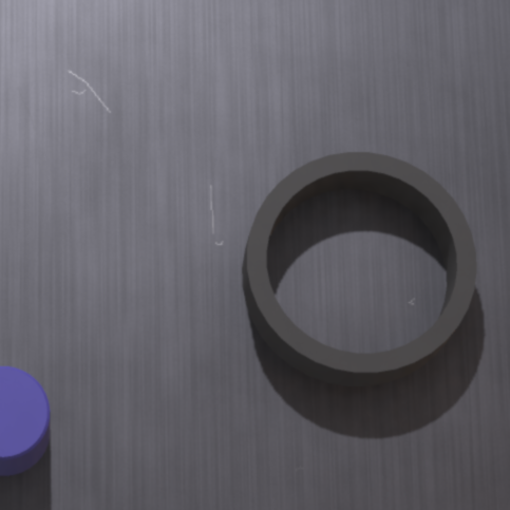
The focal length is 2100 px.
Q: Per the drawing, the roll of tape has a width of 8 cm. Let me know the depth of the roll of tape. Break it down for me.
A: True span = 8.0 cm (your figure)
Opposite edges: (250, 230), (466, 308)
Apparent span = √((466 - 250)² + (308 - 230)²) = 230 px
Distance = focal length × true span / apparent span = 2100 × 8.0 / 230 = 73.0 cm
